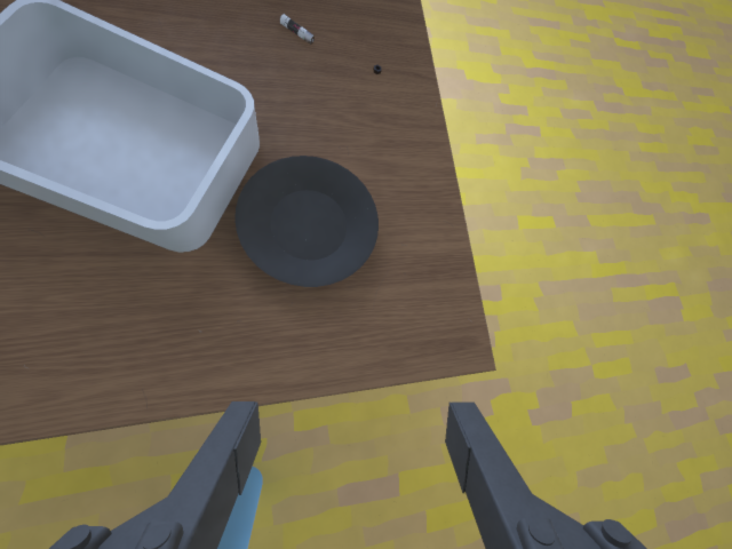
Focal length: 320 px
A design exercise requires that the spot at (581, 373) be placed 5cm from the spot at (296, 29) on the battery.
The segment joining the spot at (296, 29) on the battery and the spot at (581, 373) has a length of 143.1cm.
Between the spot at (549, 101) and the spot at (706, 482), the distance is 175.5cm.
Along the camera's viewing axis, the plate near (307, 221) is 33.3cm out.
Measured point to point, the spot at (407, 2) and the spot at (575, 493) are 148.9cm apart.
